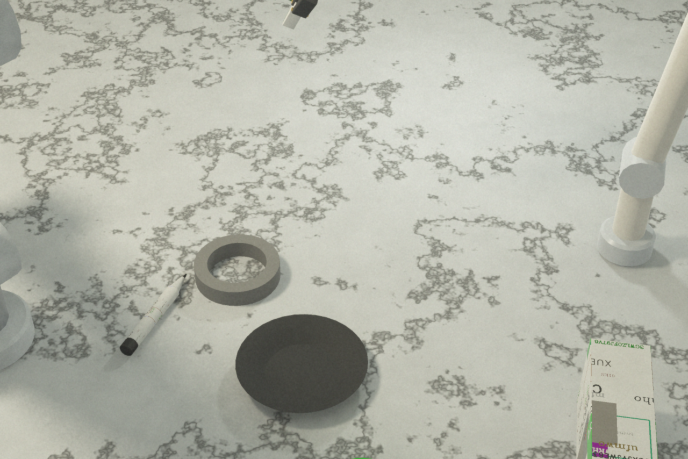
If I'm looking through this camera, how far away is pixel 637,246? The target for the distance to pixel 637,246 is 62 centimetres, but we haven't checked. Roughly 138.1 centimetres.
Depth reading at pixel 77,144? Roughly 160.4 centimetres.
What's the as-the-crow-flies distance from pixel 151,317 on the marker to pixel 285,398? Roughly 20.5 centimetres.
